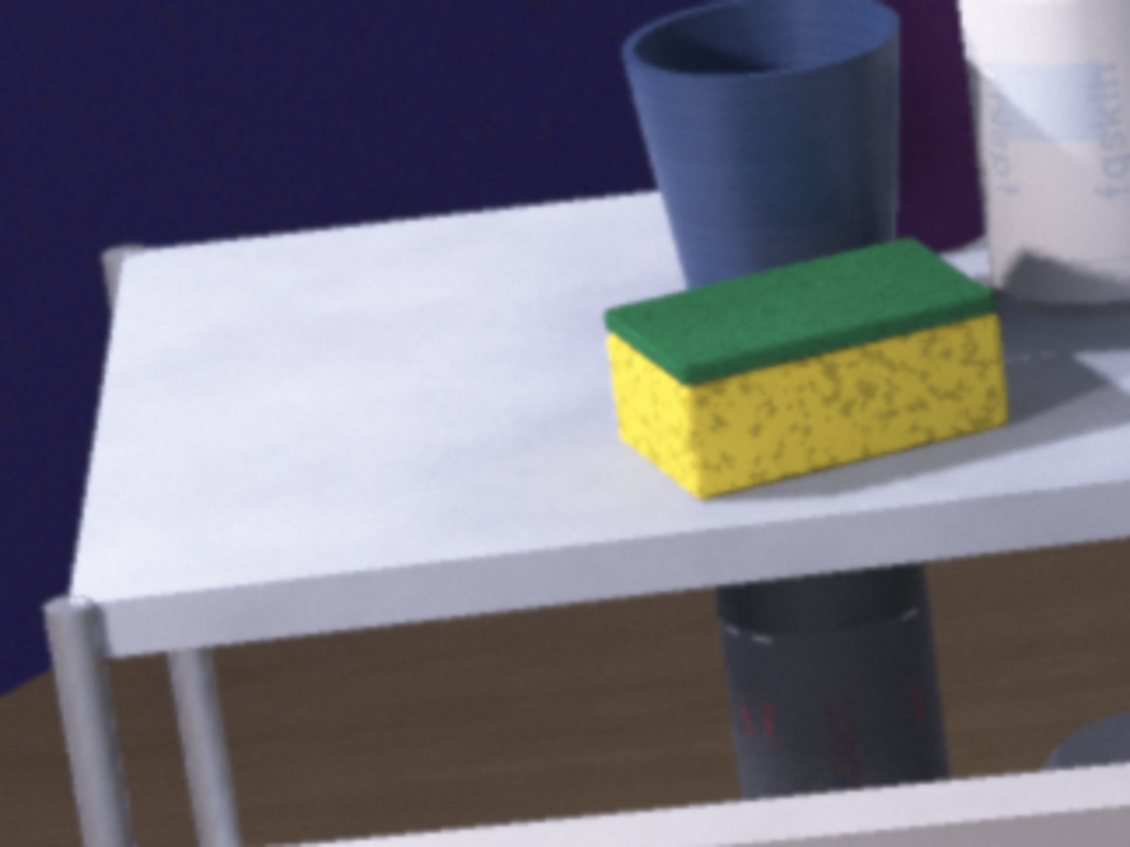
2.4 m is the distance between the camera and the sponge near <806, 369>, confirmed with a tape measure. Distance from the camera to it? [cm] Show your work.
Distance = 240.0 cm (as stated)
There's nothing to calculate: the depth is 240.0 cm.
